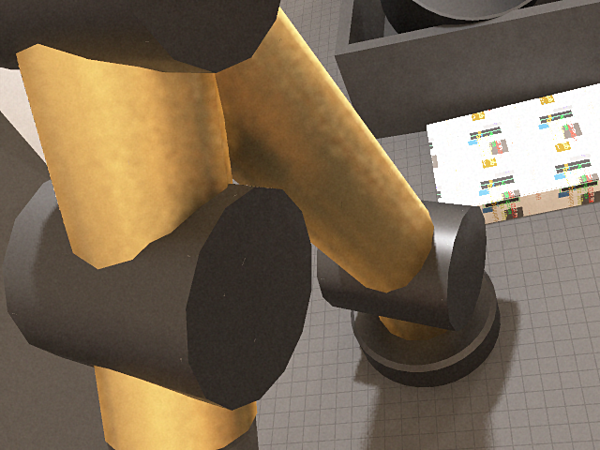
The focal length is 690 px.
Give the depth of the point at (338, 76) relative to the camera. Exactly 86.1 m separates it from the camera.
86.1 m can't be right. It looks like about 86.1 cm.
